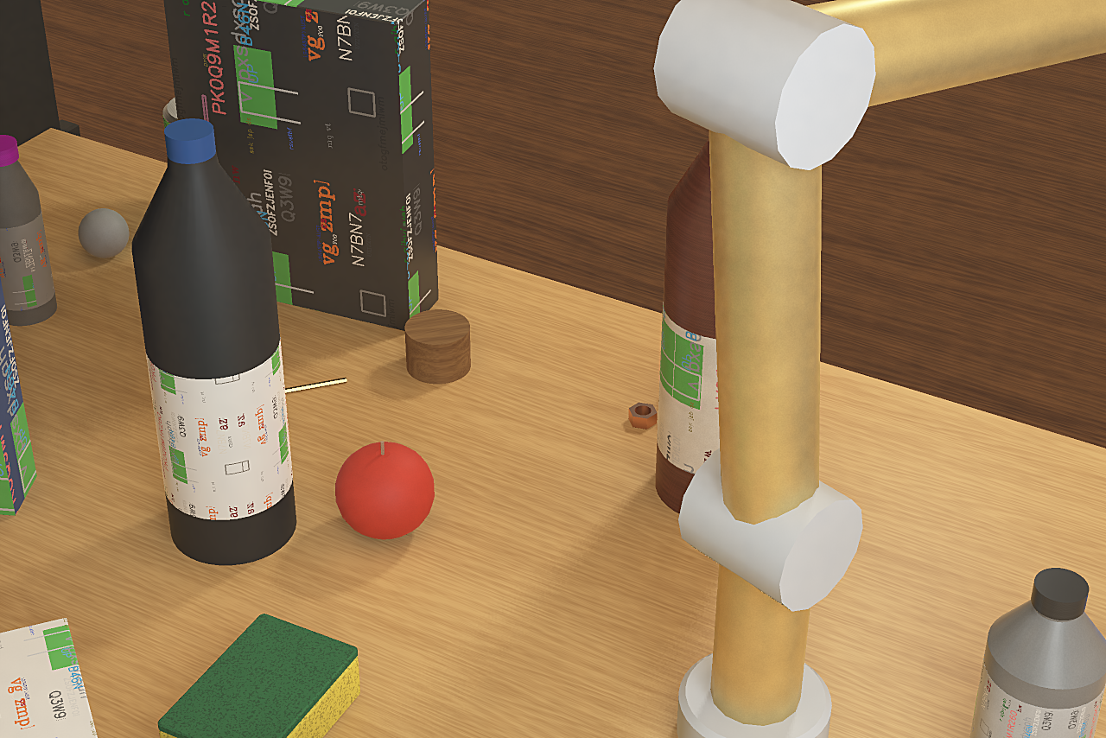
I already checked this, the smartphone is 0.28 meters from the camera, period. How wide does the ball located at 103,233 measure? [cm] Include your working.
Depth: about 162.7 cm
Edges: (85, 215), (121, 251)
Apparent size = sqrt((121 - 85)^2 + (251 - 215)^2) = 51 px
Focal length: about 1910 px
Physical size = depth * apparent size / focal length = 162.7 * 51 / 1910 = 4.3 cm
